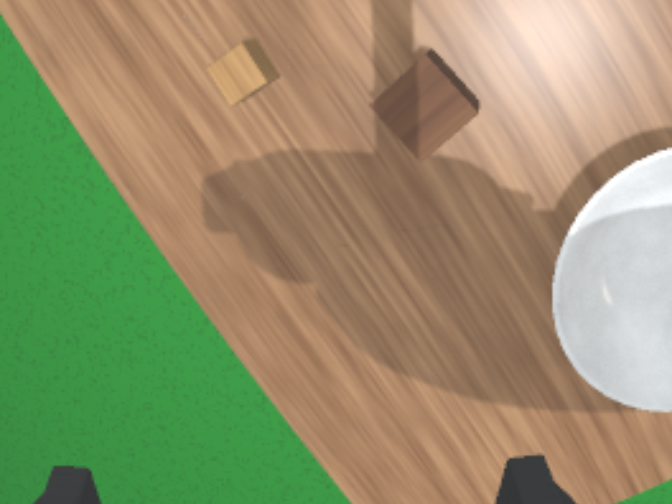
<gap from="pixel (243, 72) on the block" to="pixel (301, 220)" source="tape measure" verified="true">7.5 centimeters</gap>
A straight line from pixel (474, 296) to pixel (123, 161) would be 18.1 centimeters long.
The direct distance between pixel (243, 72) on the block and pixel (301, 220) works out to 7.5 centimeters.
